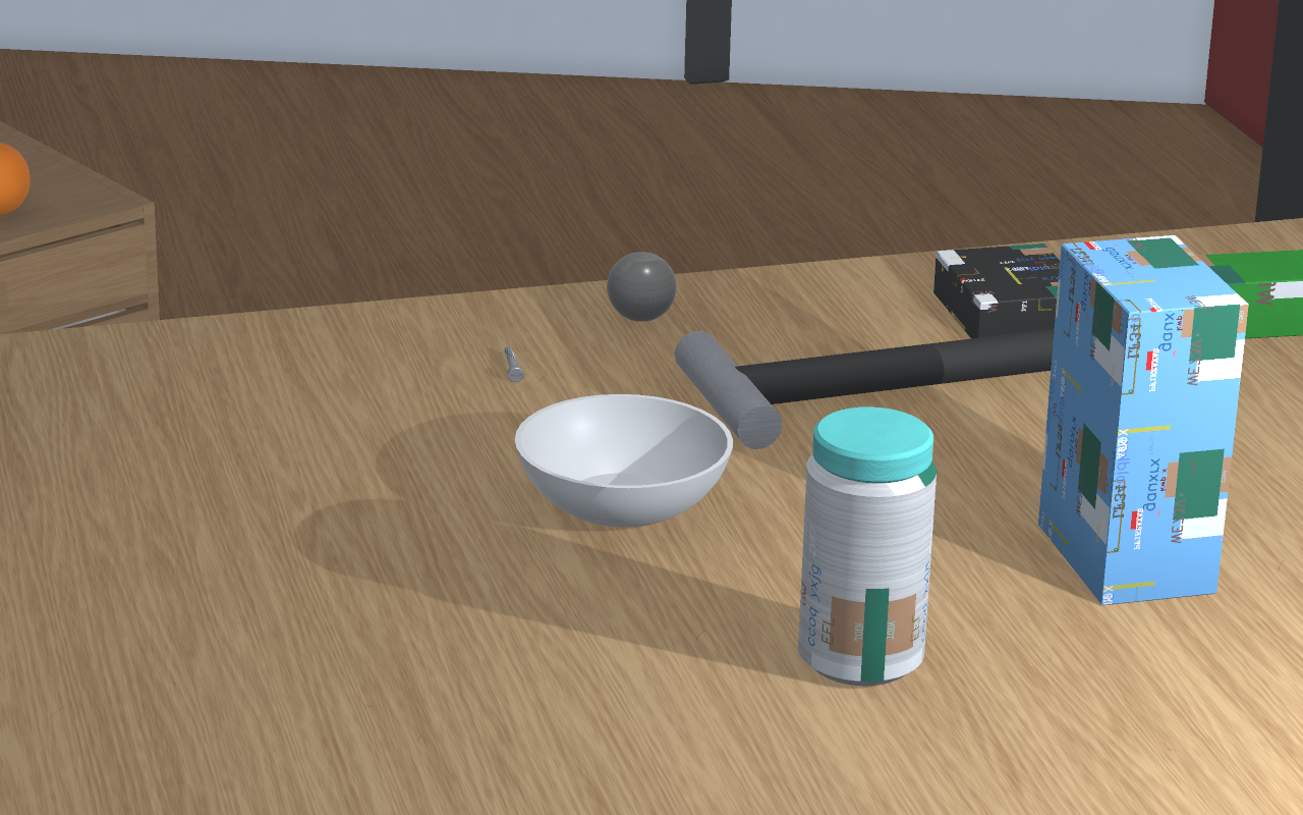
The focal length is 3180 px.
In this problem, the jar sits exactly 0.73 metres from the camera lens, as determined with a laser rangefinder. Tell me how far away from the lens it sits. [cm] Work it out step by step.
Depth = 73.0 cm, as given
There's nothing to calculate: the depth is 73.0 cm.
